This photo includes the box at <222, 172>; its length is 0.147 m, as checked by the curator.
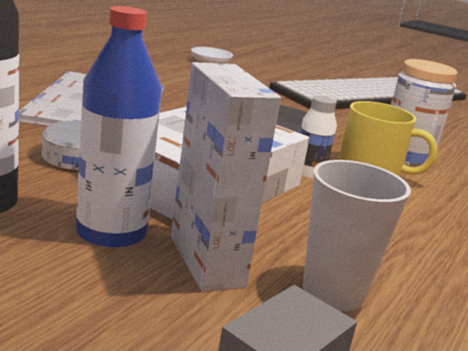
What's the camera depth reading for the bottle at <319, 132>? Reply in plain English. The depth is 0.58 m.
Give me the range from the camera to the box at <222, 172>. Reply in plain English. 0.362 m from the camera.
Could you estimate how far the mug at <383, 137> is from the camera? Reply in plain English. It's 0.58 m away.
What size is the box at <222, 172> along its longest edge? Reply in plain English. 0.147 m.
